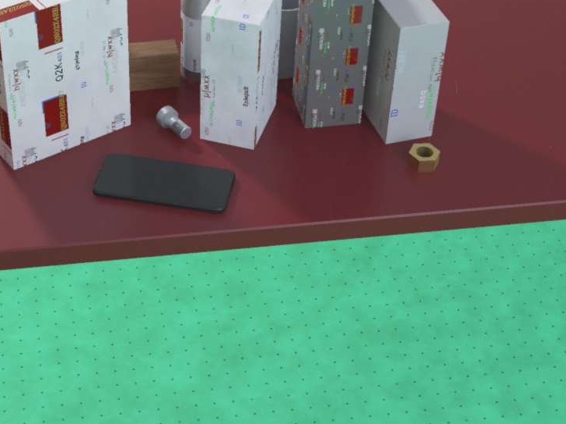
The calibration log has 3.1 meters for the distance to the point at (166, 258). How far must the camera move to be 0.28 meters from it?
2.82 meters
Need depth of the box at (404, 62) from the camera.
approximately 1.73 meters
